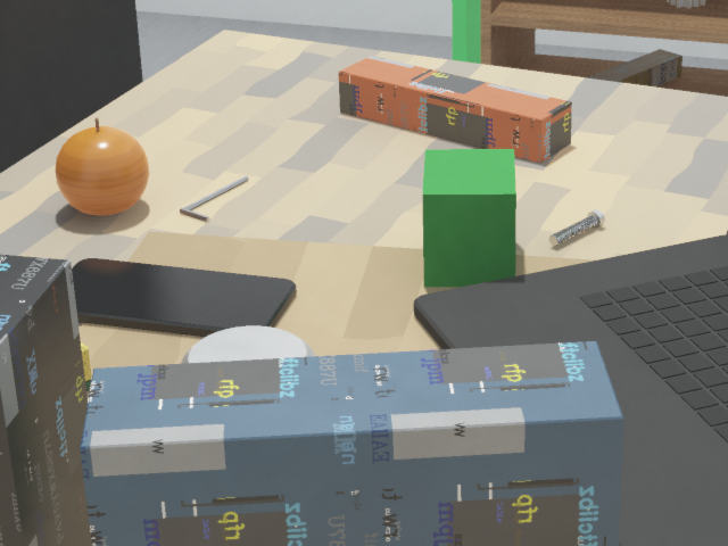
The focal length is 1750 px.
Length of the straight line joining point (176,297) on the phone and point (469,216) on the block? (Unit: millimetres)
roughly 200 millimeters
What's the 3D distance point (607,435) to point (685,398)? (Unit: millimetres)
~296 millimeters
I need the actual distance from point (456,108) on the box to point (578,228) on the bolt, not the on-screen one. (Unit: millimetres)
It comes to 196 millimeters.
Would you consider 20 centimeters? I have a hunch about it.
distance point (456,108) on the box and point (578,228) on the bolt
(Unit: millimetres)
Roughly 196 millimeters.
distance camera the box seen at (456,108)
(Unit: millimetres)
1380 millimeters from the camera.
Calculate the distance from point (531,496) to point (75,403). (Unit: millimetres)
Roughly 245 millimeters in a straight line.
